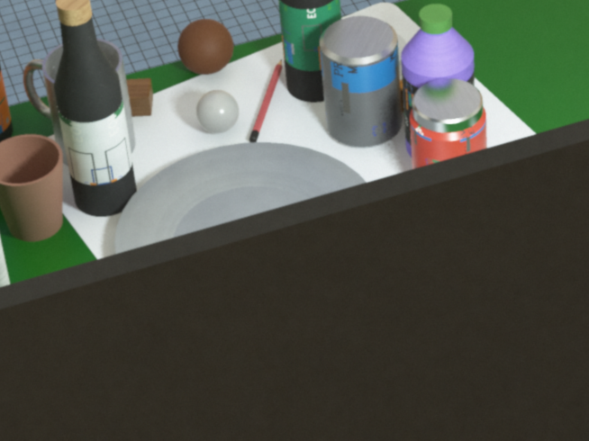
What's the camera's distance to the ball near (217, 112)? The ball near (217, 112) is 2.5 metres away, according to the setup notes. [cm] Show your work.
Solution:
Distance ≈ 250.0 cm (as stated)
There's nothing to calculate: the depth is 250.0 cm.
